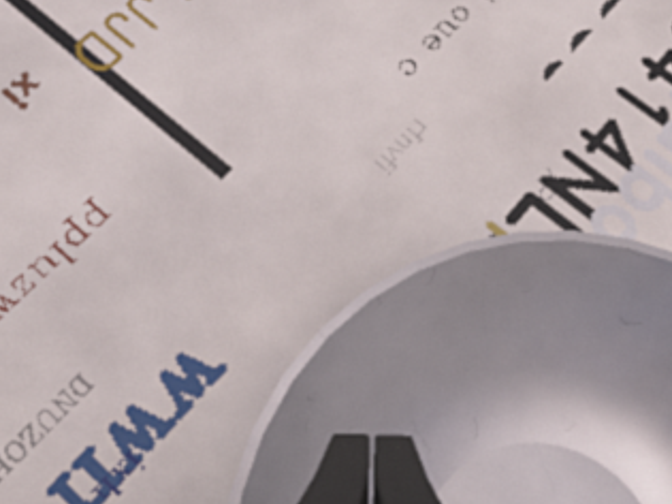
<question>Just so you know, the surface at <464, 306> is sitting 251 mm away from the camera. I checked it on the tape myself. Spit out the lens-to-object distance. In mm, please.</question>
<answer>251 mm.</answer>
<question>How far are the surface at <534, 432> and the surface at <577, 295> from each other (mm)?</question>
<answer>48 mm.</answer>
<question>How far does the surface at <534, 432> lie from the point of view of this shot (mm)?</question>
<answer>265 mm.</answer>
